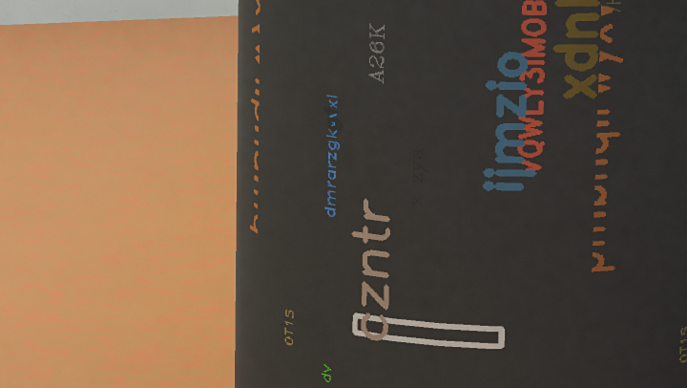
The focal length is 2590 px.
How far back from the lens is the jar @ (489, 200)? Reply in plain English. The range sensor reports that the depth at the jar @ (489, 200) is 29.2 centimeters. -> 29.2 centimeters.
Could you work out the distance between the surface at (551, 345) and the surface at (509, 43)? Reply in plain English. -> It comes to 3.5 centimeters.
